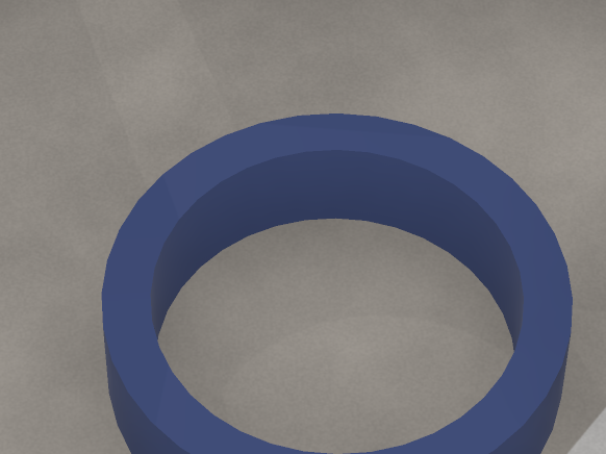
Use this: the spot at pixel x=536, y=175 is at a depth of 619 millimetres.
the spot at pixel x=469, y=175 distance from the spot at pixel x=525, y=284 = 30 millimetres
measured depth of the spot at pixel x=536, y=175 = 619 millimetres
